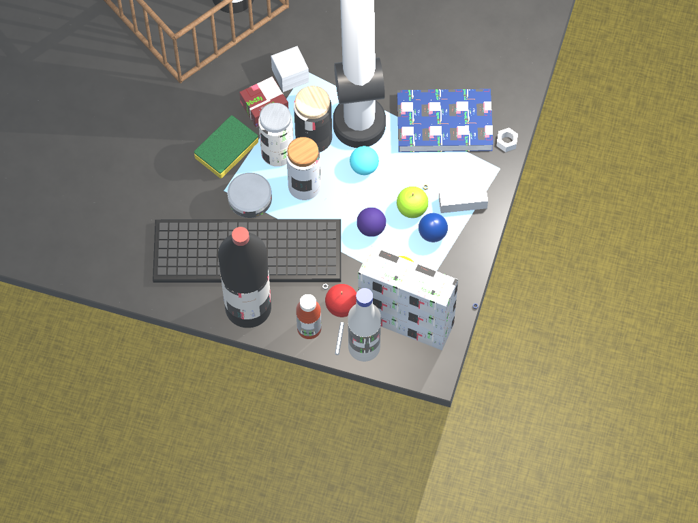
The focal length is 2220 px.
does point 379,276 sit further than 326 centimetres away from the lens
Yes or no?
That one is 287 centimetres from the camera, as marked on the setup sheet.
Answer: No
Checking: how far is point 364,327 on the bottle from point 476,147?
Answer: Approx. 37 centimetres
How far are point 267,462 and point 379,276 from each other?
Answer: Approx. 63 centimetres
